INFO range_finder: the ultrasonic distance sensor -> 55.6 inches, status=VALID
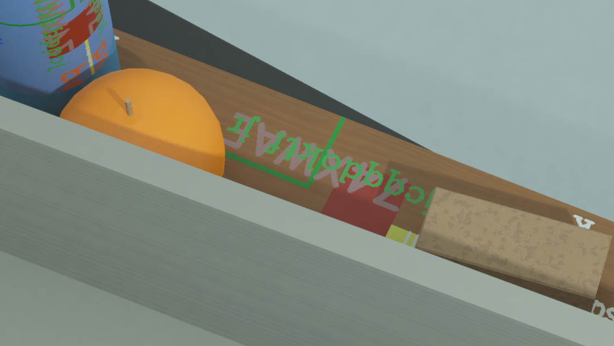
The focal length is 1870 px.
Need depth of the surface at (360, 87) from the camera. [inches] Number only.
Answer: 73.8
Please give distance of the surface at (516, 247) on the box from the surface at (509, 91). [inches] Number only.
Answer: 44.1
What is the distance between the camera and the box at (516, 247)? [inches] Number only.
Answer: 30
